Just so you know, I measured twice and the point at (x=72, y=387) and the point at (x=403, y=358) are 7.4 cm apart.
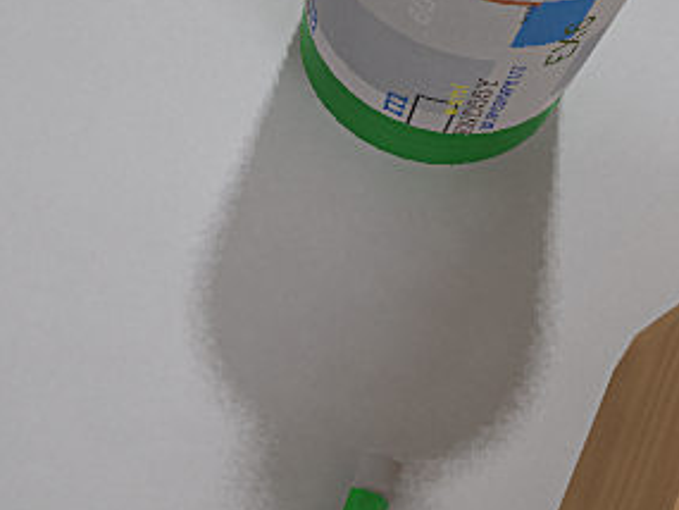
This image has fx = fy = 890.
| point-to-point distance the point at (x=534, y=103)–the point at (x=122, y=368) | 11.1 cm |
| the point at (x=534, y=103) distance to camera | 20.6 cm |
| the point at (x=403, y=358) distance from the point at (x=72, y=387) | 7.4 cm |
